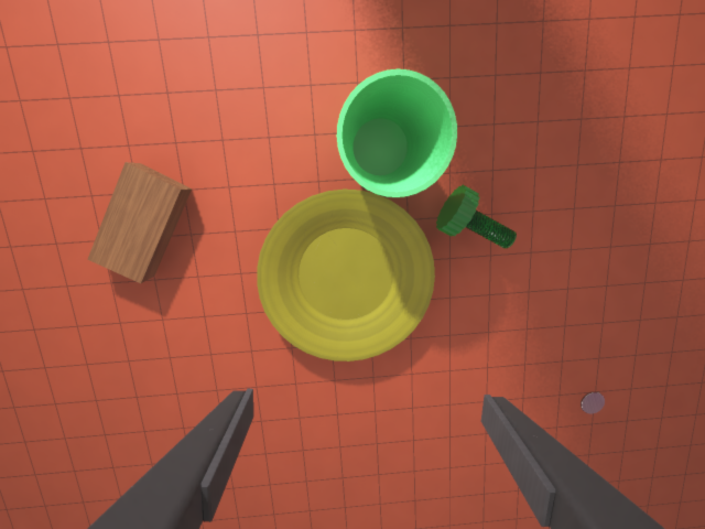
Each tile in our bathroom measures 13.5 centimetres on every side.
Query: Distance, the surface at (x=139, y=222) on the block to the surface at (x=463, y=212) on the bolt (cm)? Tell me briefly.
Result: Close to 23.7 centimetres.
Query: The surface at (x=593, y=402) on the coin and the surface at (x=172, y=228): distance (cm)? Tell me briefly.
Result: Just about 41 centimetres.
